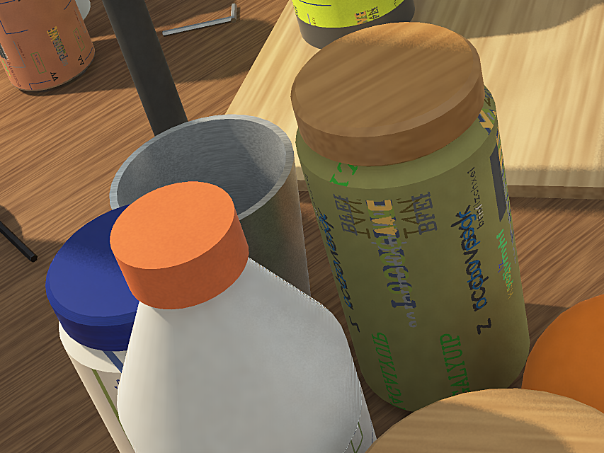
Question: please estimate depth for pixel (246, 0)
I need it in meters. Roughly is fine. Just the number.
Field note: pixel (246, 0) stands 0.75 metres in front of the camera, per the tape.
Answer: 0.75

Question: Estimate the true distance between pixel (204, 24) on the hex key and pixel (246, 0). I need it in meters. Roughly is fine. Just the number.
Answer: 0.04

